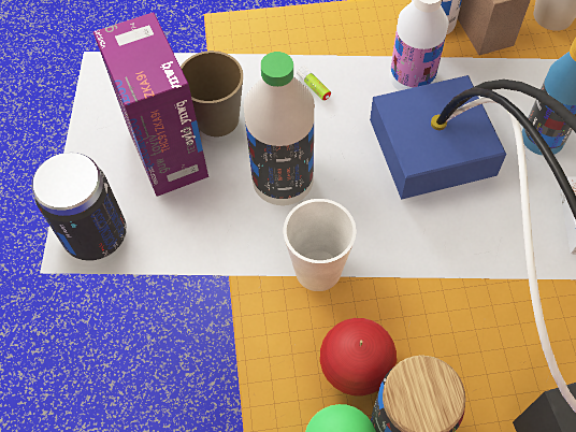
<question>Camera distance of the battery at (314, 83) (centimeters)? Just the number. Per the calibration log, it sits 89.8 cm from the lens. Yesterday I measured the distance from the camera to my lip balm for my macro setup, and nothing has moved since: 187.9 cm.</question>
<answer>89.8</answer>
